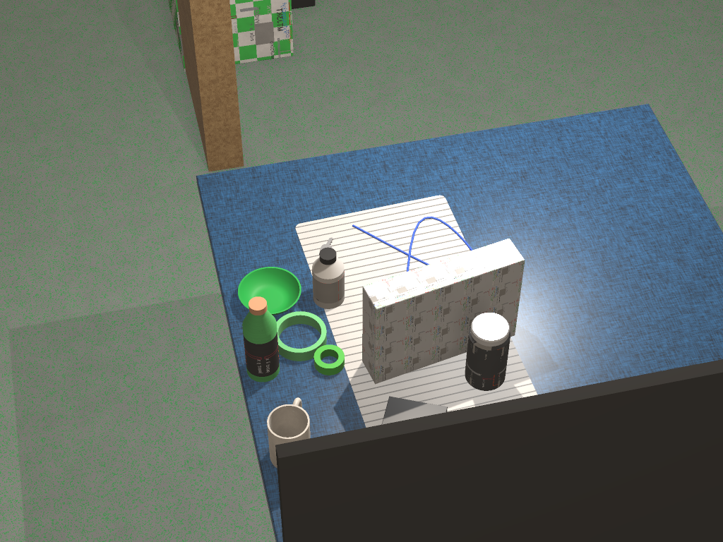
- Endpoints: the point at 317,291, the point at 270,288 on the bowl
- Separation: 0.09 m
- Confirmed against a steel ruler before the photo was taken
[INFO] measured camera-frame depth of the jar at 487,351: 1.97 m
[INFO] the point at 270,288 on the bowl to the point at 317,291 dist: 0.09 m
